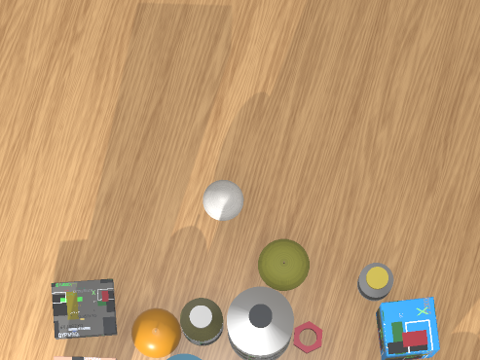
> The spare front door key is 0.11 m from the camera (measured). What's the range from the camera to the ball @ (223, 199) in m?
Depth: 4.05 m.
